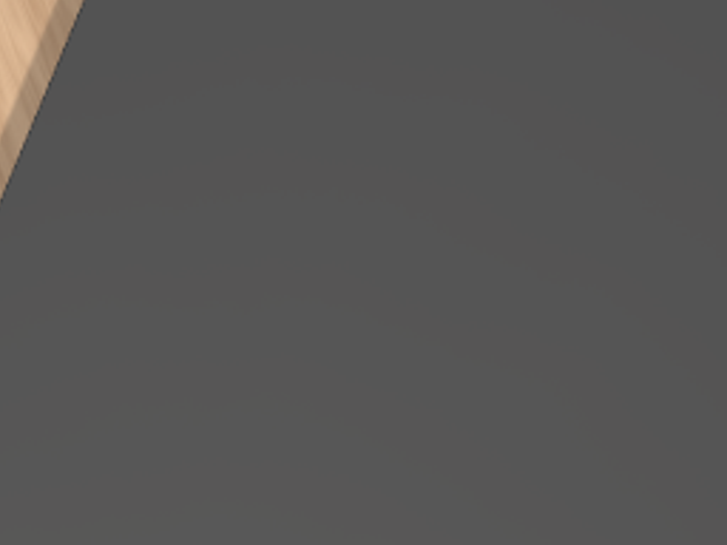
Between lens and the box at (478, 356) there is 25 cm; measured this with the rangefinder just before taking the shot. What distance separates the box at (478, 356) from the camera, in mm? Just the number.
250

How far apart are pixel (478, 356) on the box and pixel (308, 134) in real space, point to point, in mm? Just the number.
60

